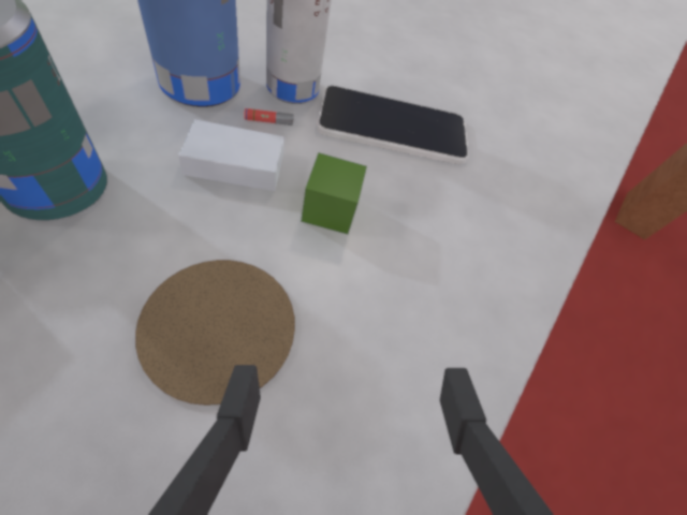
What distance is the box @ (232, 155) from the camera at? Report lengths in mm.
294 mm
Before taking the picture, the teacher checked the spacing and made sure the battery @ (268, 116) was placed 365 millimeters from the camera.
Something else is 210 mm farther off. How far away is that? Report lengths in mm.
575 mm
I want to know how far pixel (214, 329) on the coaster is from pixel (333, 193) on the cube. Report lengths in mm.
128 mm
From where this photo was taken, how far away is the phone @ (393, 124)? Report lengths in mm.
393 mm
